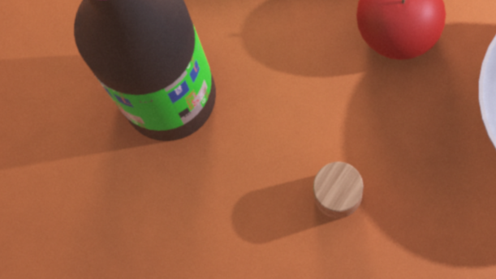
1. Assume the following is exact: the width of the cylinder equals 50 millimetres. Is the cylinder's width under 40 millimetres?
No
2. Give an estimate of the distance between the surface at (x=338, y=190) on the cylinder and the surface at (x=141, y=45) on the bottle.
309 millimetres
